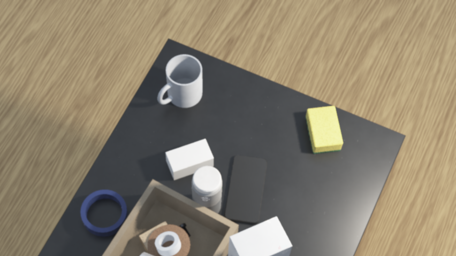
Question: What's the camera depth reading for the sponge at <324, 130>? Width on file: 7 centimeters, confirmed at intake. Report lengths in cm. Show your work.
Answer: Real size = 7.0 cm, as given
Opposite edges: (309, 133), (339, 126)
Apparent size = sqrt((339 - 309)**2 + (133 - 126)**2) = 31 px
Focal length ~ 810 px
Depth = focal length * real size / apparent size = 810 * 7.0 / 31 = 182.9 cm
